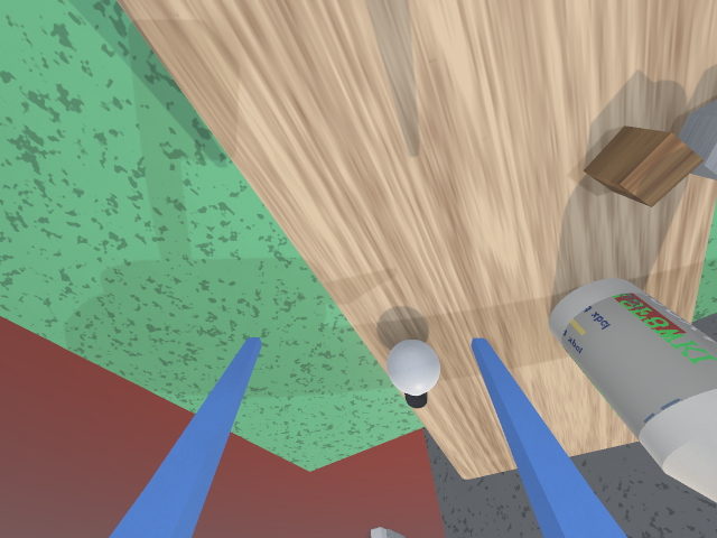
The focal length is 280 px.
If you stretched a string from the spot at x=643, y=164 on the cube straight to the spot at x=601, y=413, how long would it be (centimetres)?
25.3

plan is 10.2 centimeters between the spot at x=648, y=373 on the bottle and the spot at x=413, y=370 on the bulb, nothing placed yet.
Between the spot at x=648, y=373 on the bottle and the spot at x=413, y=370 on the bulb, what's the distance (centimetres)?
11.2

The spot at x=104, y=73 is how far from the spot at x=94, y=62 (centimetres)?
0.4

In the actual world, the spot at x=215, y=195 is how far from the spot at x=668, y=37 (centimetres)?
20.7

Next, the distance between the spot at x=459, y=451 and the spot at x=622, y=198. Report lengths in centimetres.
27.4

